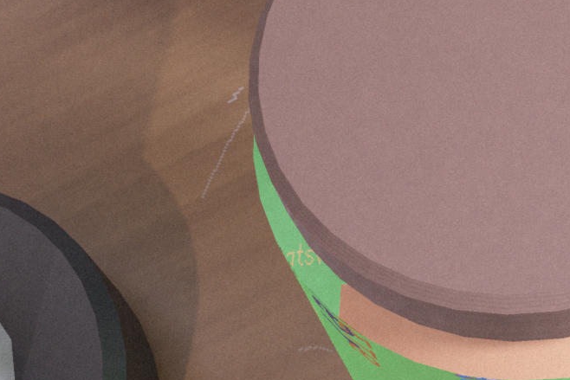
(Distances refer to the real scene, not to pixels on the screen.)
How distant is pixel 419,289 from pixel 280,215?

Around 1.4 inches.

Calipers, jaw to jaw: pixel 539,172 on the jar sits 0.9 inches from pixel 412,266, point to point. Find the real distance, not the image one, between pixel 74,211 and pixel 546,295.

Around 8.4 inches.

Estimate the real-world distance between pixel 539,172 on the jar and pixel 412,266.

0.9 inches.

